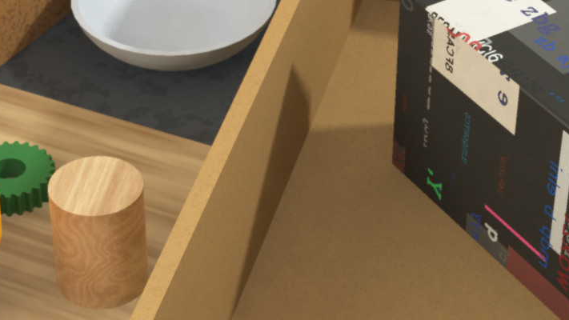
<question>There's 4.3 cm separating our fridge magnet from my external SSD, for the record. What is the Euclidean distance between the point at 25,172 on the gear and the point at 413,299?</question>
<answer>15.7 cm.</answer>
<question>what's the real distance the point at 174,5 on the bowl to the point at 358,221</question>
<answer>16.3 cm.</answer>
